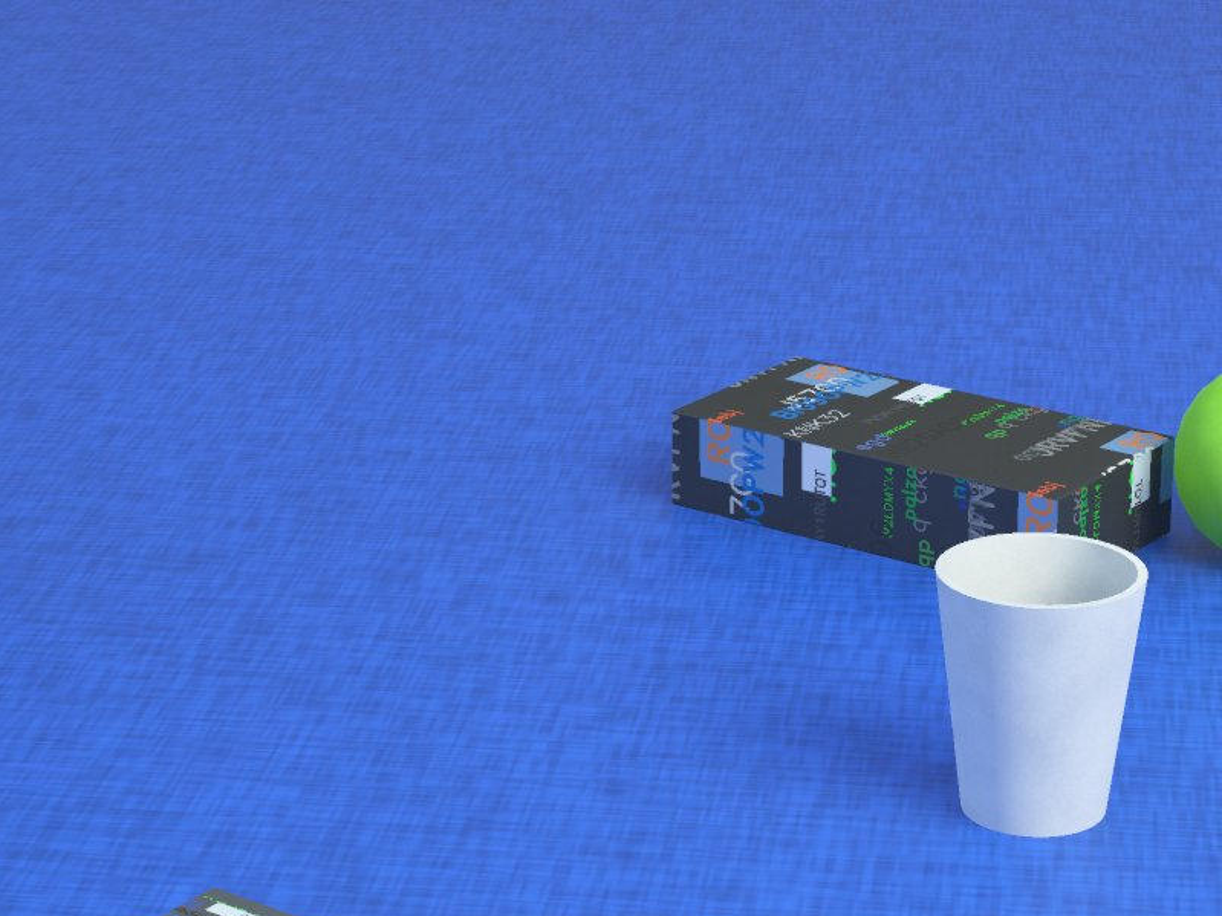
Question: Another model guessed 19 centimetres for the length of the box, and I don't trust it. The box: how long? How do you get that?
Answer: Distance ≈ 136.9 cm
Opposite edges: (671, 421), (1169, 527)
Size in the image = sqrt((1169 - 671)^2 + (527 - 421)^2) = 509 px
Focal length ≈ 3440 px
Real size = distance * size in the image / focal length = 136.9 * 509 / 3440 = 20.3 cm
